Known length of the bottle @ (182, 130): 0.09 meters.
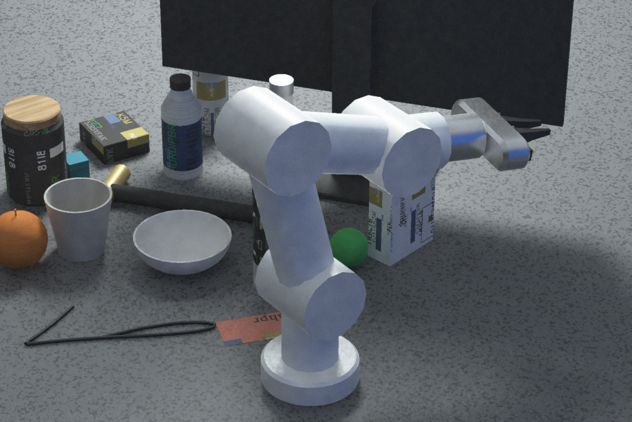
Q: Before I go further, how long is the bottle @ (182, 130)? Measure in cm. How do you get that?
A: Actual size = 9.0 cm (given)
So the length is 9.0 cm.
